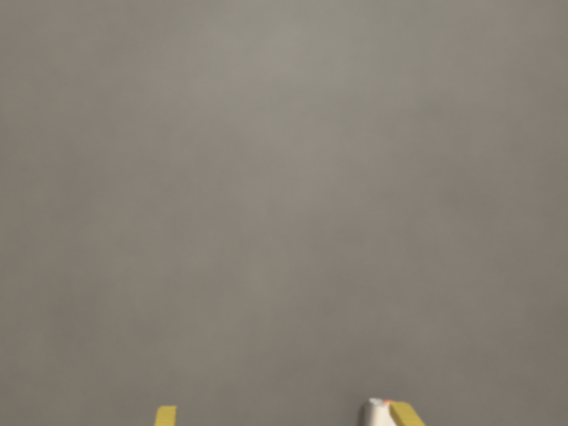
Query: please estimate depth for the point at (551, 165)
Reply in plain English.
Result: 22.2 cm.
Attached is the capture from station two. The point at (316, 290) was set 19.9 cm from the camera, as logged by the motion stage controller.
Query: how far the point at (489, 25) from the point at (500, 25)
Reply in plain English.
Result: I get 0.5 cm.
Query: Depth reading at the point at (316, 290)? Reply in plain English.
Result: It's 19.9 cm away.
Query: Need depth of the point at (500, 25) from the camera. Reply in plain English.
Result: Depth: 23.3 cm.
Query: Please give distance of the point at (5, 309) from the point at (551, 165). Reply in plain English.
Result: I get 25.6 cm.
